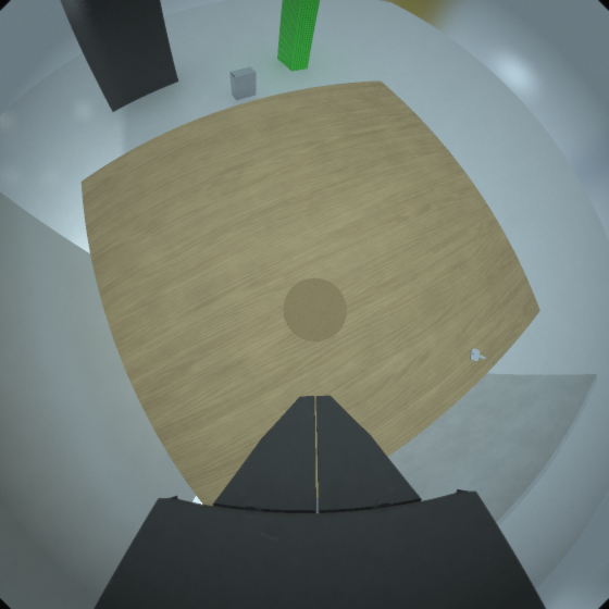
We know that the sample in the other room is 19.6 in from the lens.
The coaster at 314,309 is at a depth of 16.6 in.
